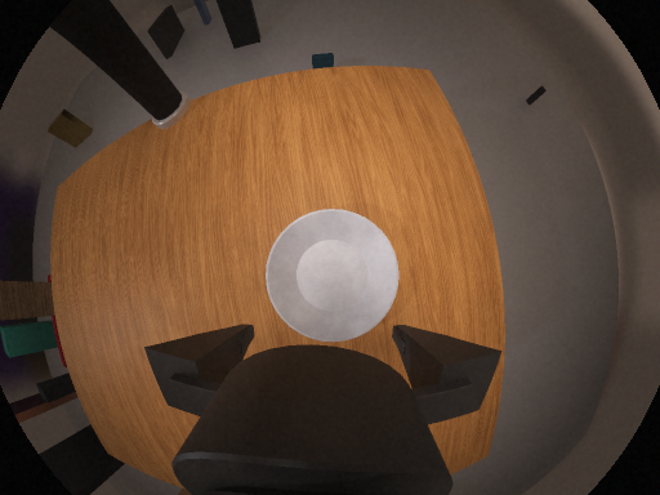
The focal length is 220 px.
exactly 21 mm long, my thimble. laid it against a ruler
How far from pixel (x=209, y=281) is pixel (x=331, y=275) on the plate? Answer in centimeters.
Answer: 17.9 centimeters
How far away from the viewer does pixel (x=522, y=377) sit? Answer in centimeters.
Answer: 113.3 centimeters
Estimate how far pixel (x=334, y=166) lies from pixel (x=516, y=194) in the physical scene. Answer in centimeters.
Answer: 177.7 centimeters
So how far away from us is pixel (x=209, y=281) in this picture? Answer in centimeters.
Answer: 28.9 centimeters
